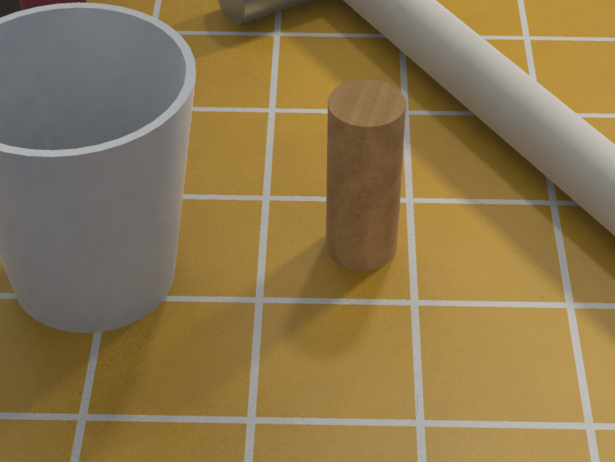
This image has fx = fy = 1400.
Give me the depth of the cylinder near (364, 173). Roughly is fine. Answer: 0.46m
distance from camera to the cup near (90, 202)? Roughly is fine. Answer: 0.41m
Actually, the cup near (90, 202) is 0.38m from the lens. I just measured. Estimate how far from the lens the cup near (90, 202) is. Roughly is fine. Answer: 0.38m
